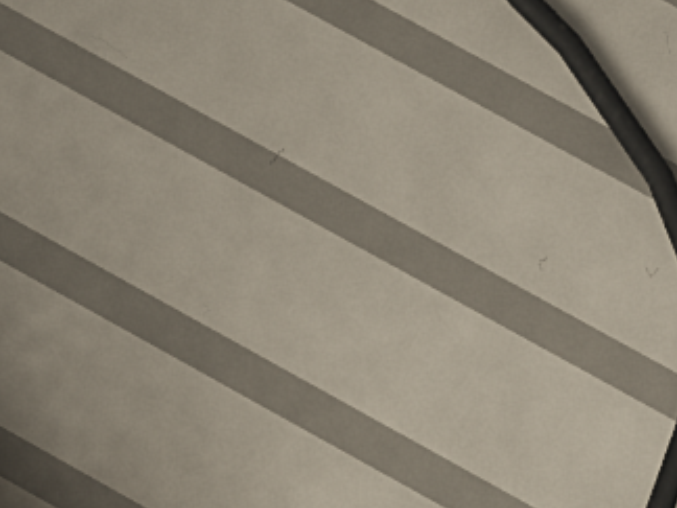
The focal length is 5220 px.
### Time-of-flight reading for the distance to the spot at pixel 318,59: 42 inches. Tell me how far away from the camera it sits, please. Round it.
42 inches

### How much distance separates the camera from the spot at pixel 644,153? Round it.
41 inches

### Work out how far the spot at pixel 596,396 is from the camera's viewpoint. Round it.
41 inches

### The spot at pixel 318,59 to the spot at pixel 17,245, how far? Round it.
3 inches

